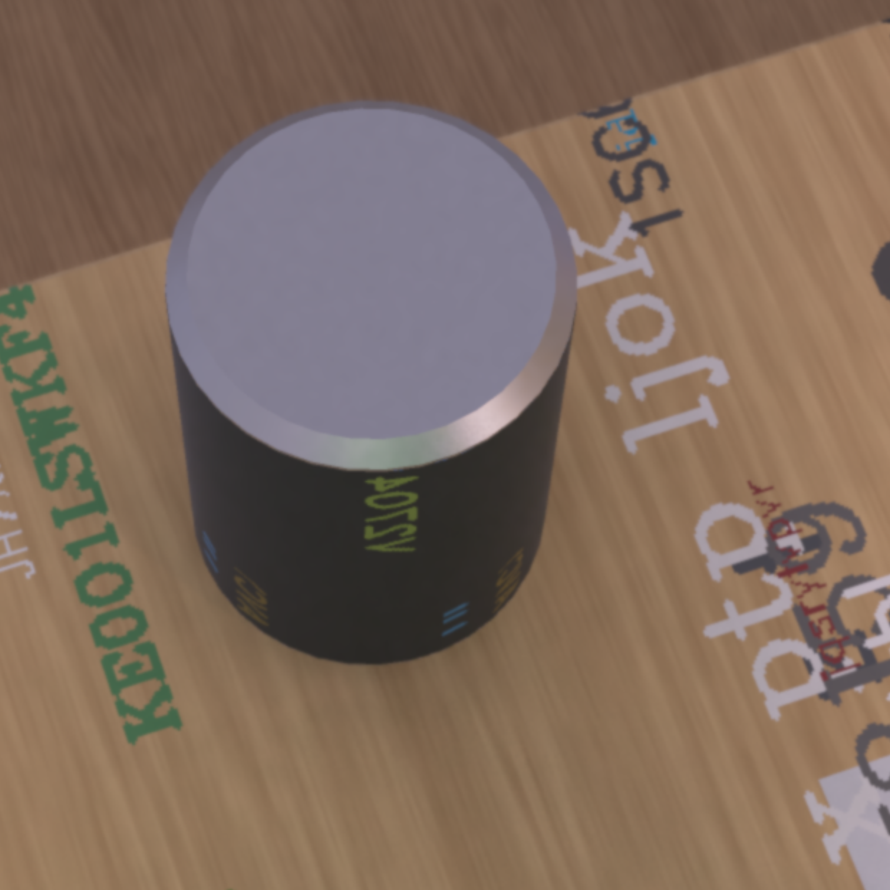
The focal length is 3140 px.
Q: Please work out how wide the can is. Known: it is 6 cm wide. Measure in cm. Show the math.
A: Real size = 6.0 cm (as stated)
So the width is 6.0 cm.
